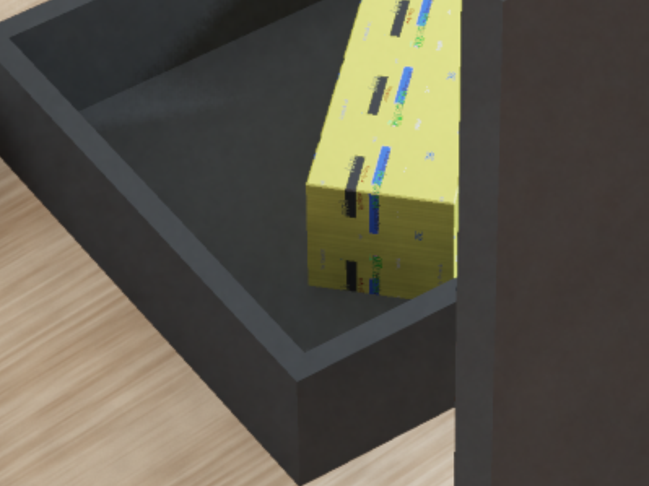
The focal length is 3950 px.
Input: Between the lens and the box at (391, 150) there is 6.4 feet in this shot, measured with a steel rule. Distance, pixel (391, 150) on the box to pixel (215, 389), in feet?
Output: ~0.5 feet
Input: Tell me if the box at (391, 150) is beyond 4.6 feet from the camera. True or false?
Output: true
